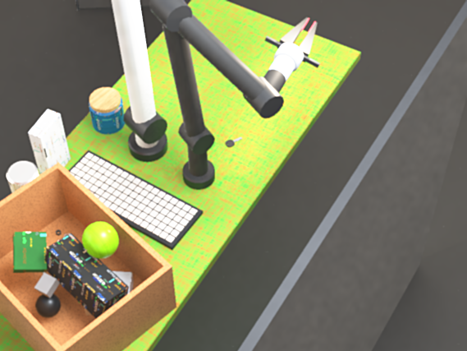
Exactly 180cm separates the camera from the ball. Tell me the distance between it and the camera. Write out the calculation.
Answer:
Distance ~ 180.0 cm (your figure)
So the depth is 180.0 cm.
